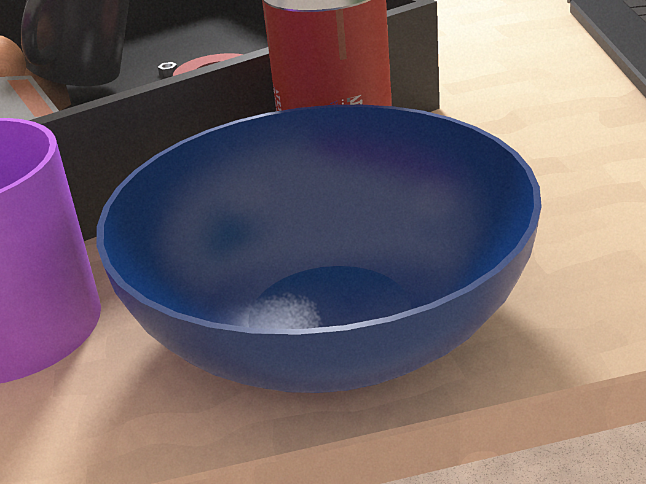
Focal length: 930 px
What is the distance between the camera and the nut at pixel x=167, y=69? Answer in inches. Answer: The camera sees the nut at pixel x=167, y=69 at a depth of 28.1in.
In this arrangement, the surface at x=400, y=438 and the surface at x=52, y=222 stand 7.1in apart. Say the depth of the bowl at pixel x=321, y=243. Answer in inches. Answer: Seen from the camera, the bowl at pixel x=321, y=243 lies at a depth of 19.3in.
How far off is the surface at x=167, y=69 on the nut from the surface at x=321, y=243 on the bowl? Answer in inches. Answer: Going straight from the surface at x=321, y=243 on the bowl to the surface at x=167, y=69 on the nut covers 11.4in.
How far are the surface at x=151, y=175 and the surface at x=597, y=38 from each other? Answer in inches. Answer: The distance from the surface at x=151, y=175 to the surface at x=597, y=38 is 15.8in.
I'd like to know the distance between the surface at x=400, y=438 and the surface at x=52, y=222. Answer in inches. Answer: From the surface at x=400, y=438 to the surface at x=52, y=222 it is 7.1in.
